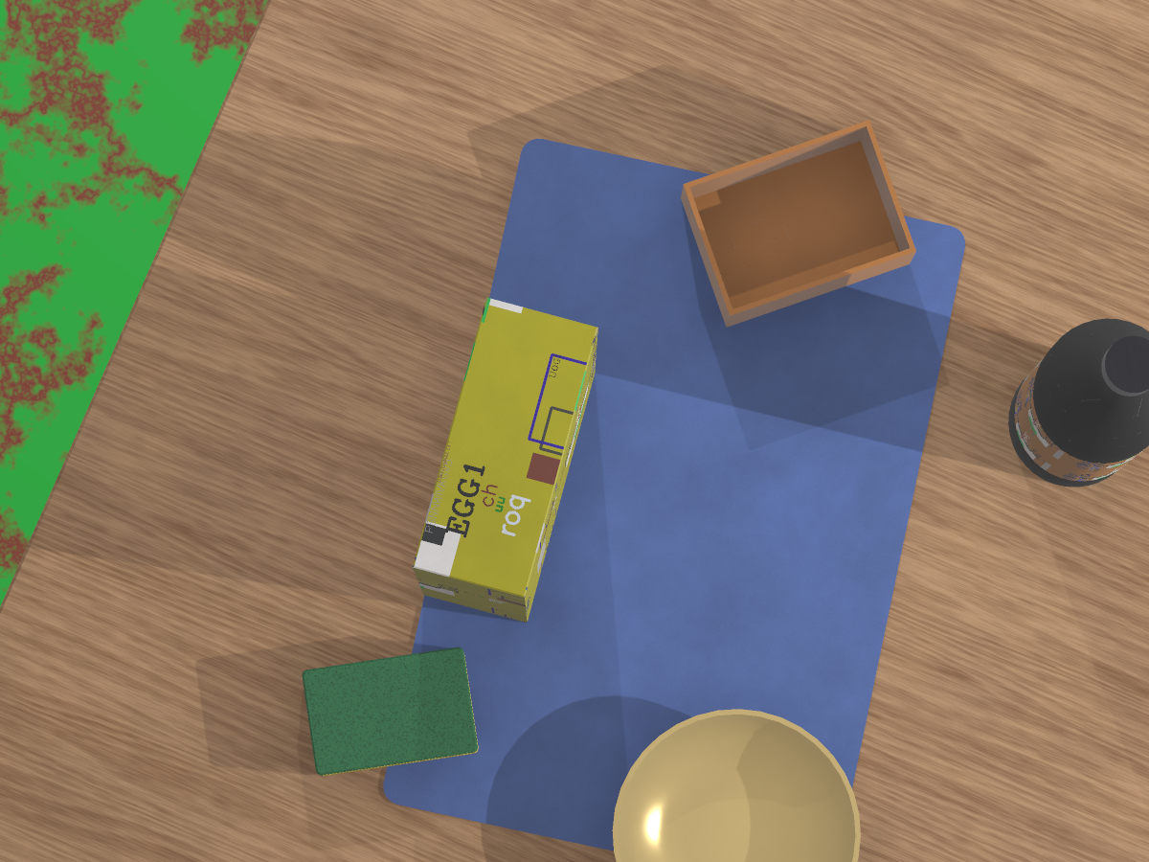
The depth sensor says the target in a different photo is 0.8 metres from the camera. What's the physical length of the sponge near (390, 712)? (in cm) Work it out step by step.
Depth: about 285.1 cm
Edge pixels: (309, 723), (470, 699)
Span in pixels = sqrt((470 - 309)^2 + (723 - 699)^2) = 163 px
Focal length: about 4980 px
Real span = depth * span in pixels / focal length = 285.1 * 163 / 4980 = 9.3 cm
